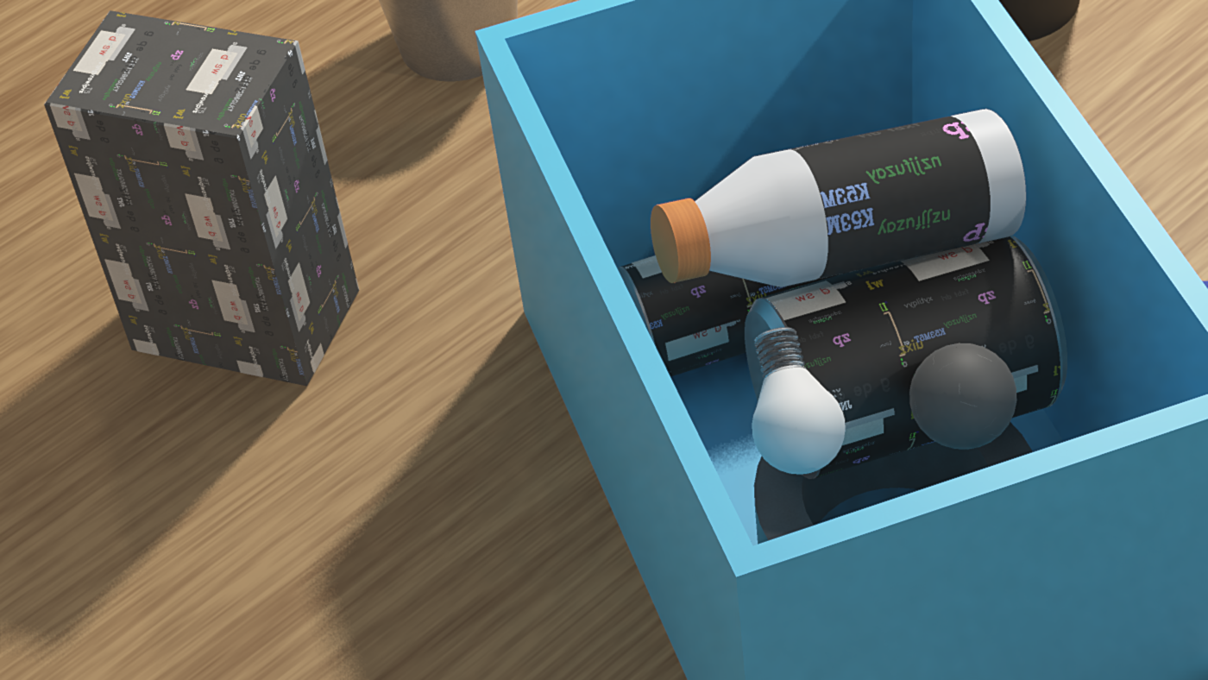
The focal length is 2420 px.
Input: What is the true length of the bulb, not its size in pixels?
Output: I make the bulb about 5.2 cm.
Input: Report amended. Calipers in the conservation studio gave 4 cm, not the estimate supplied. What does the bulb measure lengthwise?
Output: 4 cm.
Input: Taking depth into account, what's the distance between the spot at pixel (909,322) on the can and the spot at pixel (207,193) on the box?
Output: Straight line: 23.5 cm.
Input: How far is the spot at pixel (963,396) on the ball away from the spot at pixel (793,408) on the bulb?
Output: Straight line: 4.9 cm.
